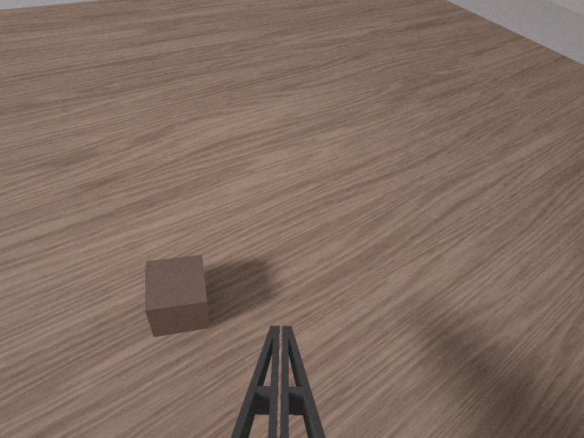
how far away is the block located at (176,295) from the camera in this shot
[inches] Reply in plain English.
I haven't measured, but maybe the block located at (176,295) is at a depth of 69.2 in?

Looks like 7.4 in.

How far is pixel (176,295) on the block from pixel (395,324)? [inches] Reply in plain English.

Estimated: 5 in.

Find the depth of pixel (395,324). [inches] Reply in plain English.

About 8.9 in from the camera.

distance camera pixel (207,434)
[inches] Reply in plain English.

Close to 6.9 in.

